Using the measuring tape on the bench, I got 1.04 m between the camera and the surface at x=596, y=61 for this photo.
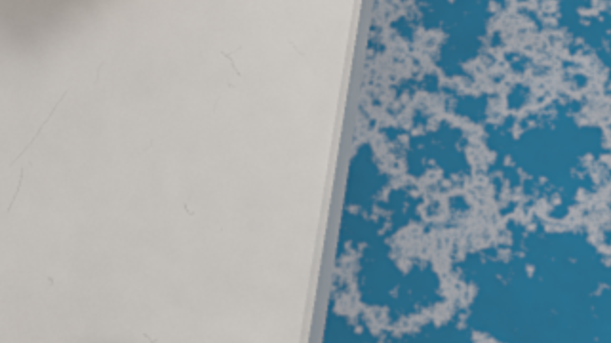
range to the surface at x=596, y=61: 1.04 m
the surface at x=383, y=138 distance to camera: 1.04 m
